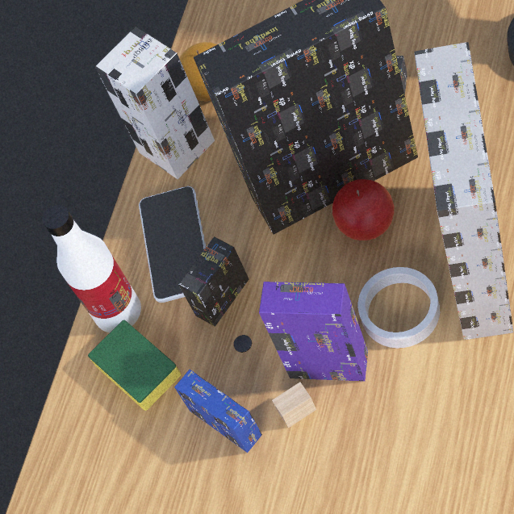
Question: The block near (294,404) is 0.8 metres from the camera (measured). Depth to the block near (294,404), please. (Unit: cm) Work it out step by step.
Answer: Distance ≈ 80.0 cm, as given
There's nothing to calculate: the depth is 80.0 cm.
